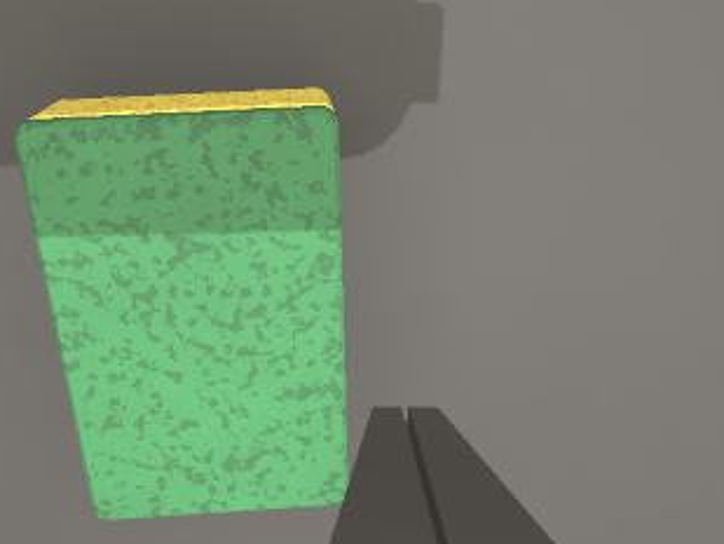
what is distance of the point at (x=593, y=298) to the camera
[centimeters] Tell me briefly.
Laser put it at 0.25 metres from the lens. That's 25 centimeters.
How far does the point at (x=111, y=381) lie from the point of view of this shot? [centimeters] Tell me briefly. That's 20.2 centimeters.
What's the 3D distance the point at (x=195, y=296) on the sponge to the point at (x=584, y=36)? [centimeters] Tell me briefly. I get 12.9 centimeters.
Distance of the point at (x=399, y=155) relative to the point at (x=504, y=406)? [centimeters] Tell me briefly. 9.6 centimeters
